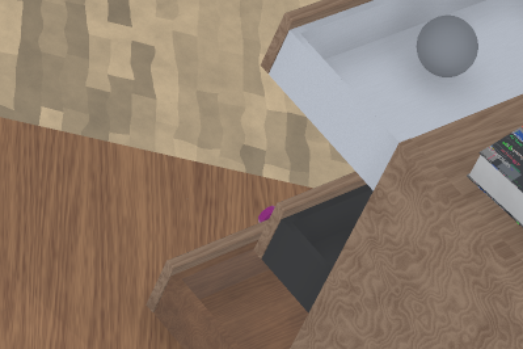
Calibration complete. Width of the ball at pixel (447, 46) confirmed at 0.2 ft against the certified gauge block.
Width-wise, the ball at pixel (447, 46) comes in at 0.2 ft.
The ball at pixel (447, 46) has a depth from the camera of 9.9 ft.
